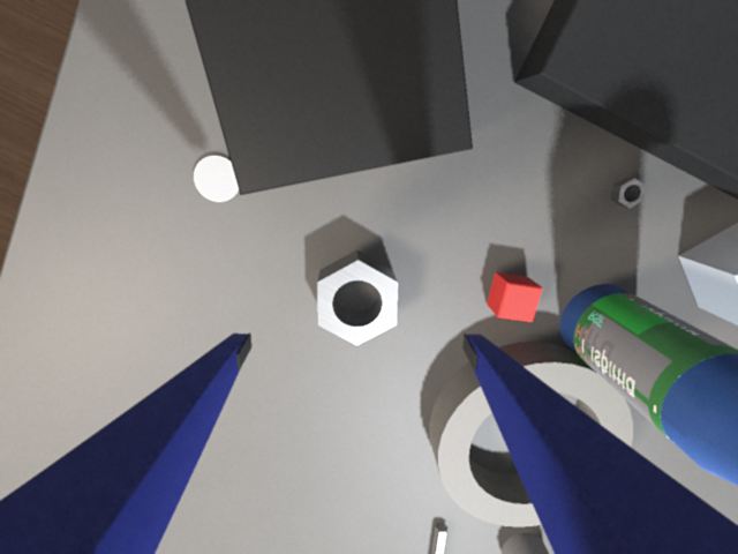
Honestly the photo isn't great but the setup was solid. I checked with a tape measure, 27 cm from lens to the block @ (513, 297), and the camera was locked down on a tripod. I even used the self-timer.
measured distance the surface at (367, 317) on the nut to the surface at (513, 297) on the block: 9.6 cm
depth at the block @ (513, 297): 27 cm
